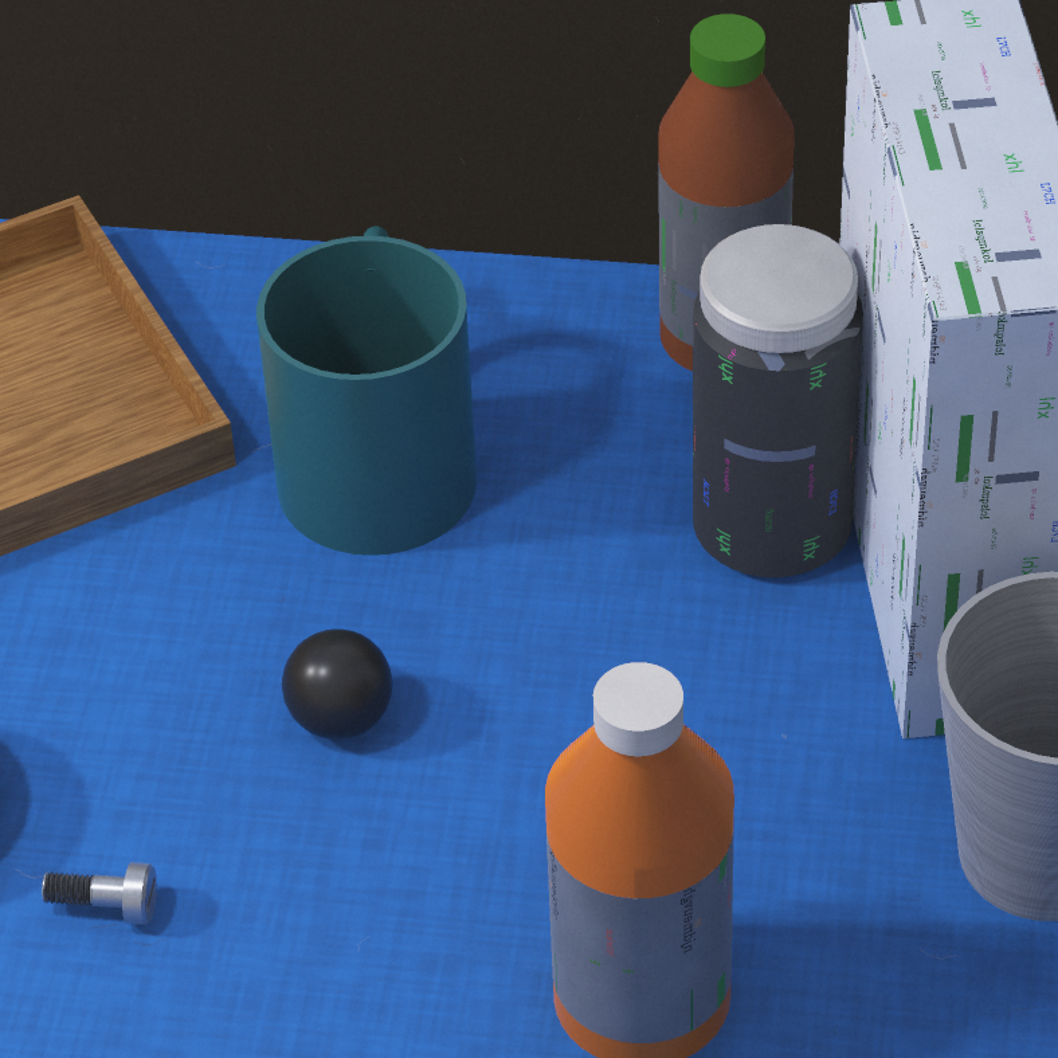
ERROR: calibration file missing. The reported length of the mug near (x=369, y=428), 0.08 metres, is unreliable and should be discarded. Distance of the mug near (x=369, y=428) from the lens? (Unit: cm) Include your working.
Actual span ≈ 13.0 cm
Opposite edges: (352, 236), (390, 554)
Span in pixels = √((390 − 352)² + (554 − 236)²) = 320 px
Focal length ≈ 3560 px
Depth = focal length × actual span / span in pixels = 3560 × 13.0 / 320 = 144.6 cm
